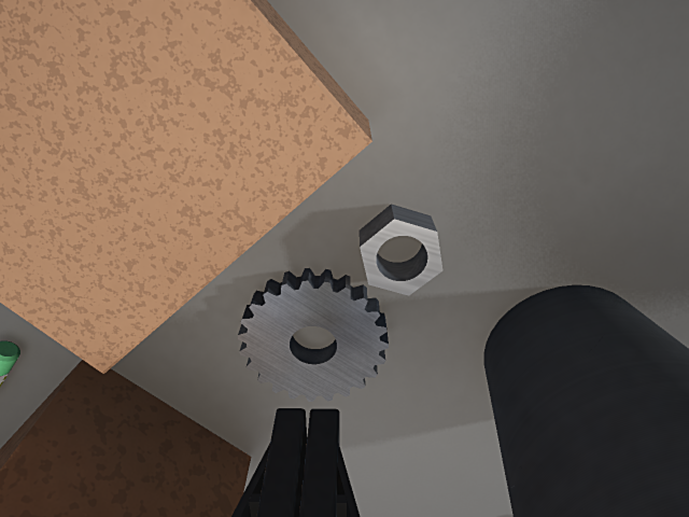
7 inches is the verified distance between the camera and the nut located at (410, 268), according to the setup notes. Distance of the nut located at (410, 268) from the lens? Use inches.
That's given as 7 inches.
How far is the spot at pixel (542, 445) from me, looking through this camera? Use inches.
5.4 inches.
